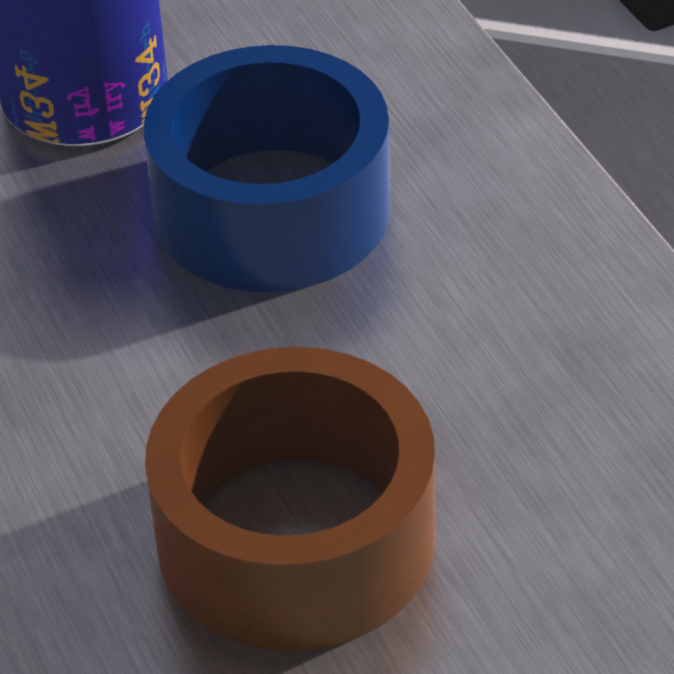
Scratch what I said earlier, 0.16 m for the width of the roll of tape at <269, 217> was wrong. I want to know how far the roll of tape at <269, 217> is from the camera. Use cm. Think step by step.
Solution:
Real size ≈ 9.6 cm
Opposite edges: (148, 170), (388, 166)
Size in the image = √((388 − 148)² + (170 − 166)²) = 240 px
Focal length ≈ 2210 px
Depth = focal length × real size ÷ size in the image = 2210 × 9.6 ÷ 240 = 88.4 cm
